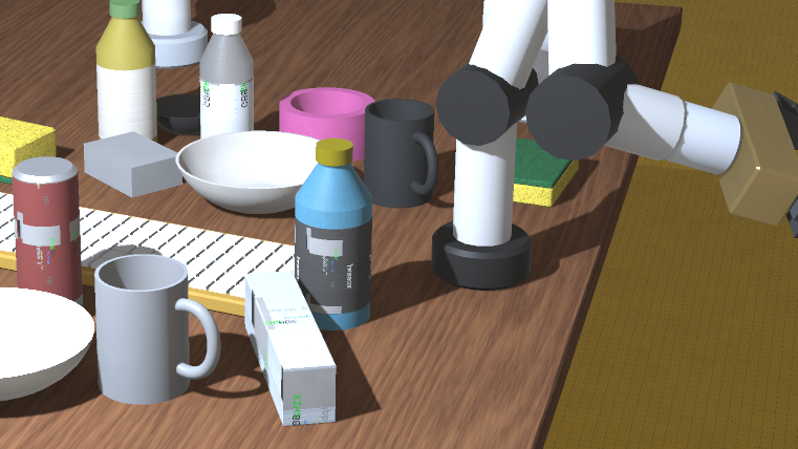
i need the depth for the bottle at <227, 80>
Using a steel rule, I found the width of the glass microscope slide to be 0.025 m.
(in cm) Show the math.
Physical span ≈ 5.2 cm
Edges: (200, 76), (253, 76)
Span in pixels = 253 - 200 = 53 px
Focal length ≈ 1940 px
Distance = focal length * physical span / span in pixels = 1940 * 5.2 / 53 = 190.3 cm
